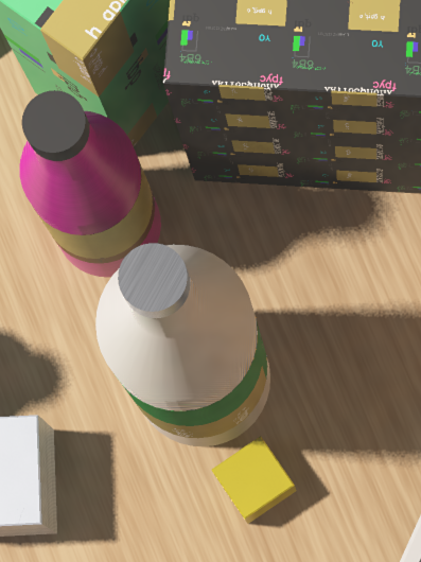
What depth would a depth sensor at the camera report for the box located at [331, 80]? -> 112.2 cm.
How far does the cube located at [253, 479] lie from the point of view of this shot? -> 126.2 cm.
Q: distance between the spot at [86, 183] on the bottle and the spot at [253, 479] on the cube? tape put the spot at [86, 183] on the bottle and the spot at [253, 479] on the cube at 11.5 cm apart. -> 11.5 cm.
